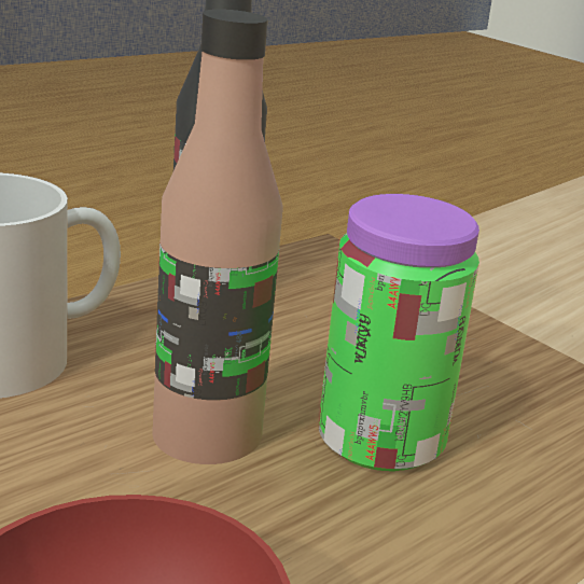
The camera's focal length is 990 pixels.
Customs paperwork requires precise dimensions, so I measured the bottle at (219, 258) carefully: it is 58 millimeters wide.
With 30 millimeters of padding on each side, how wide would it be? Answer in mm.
118 millimeters
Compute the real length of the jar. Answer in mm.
150 millimeters
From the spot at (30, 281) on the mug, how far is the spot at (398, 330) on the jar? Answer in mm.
206 millimeters
